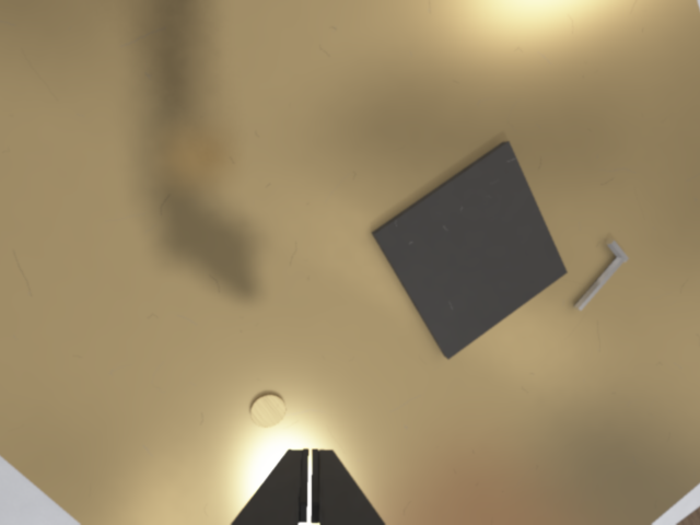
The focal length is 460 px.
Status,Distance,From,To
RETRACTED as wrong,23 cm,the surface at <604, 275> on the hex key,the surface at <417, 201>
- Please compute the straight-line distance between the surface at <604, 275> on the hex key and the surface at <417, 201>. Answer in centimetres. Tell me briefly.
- 13 cm or so.
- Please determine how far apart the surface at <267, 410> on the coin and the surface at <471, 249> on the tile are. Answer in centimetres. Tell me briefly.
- It's about 13.8 cm.
